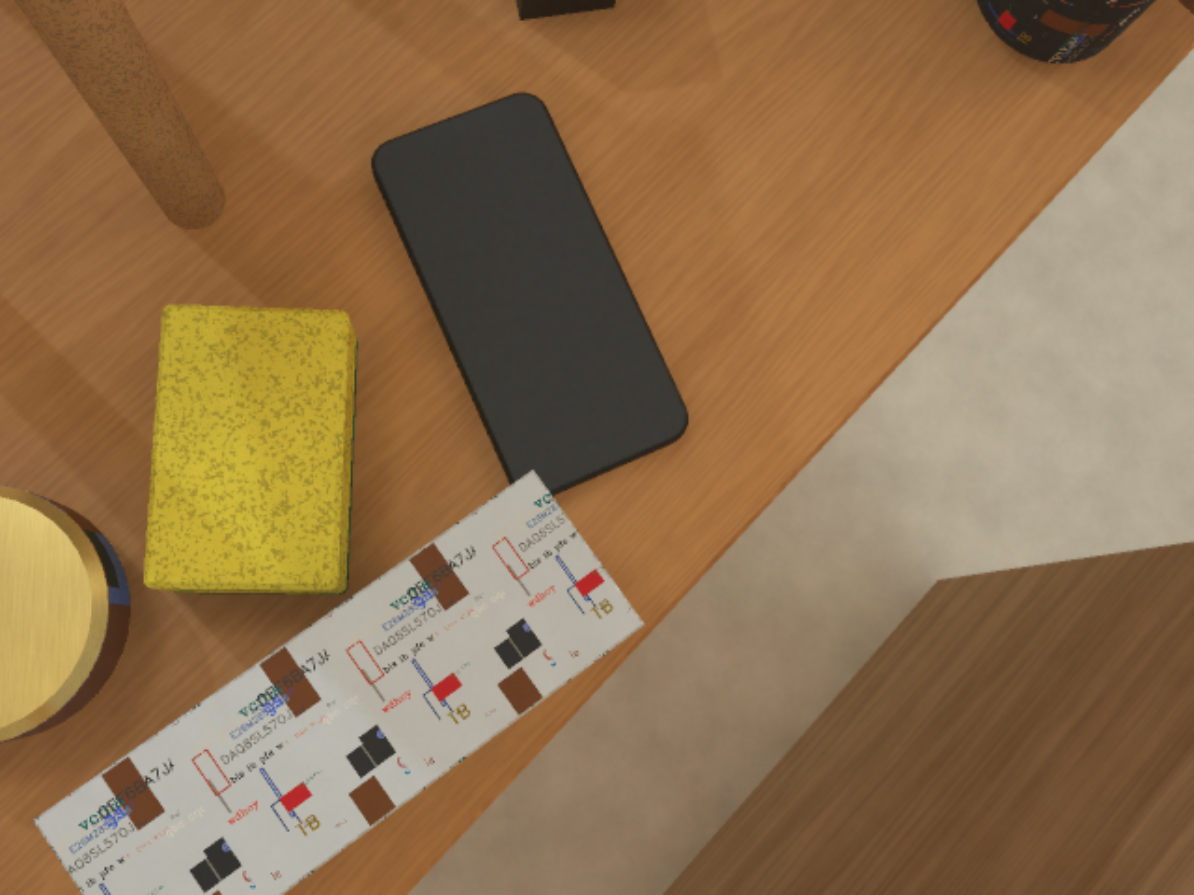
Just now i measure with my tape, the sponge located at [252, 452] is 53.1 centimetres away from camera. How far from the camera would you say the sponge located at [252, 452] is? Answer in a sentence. That's 53.1 centimetres.
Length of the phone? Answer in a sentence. It's 19.8 centimetres long.
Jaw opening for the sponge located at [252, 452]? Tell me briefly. 8.7 centimetres
